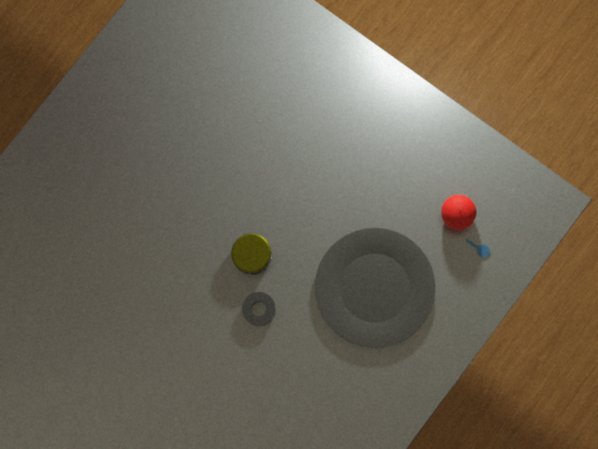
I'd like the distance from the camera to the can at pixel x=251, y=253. 259 centimetres.
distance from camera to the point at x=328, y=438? The point at x=328, y=438 sits about 255 centimetres away.
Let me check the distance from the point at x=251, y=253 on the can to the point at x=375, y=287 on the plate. Estimated: 27 centimetres.
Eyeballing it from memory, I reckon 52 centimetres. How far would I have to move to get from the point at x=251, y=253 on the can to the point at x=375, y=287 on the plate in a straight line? roughly 27 centimetres
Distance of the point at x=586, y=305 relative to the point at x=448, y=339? ~92 centimetres
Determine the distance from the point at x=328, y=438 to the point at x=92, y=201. About 72 centimetres apart.
